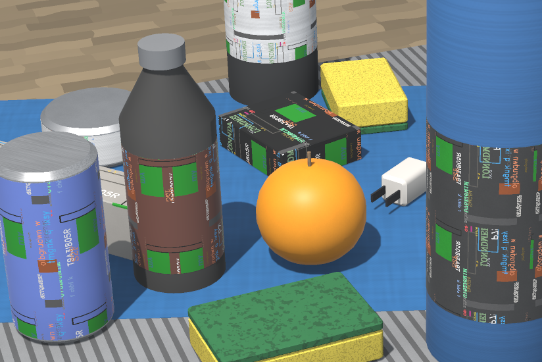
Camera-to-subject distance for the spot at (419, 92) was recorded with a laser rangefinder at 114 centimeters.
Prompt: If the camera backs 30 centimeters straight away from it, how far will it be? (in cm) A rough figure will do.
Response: Going by the figure you gave, it's 144 centimeters.

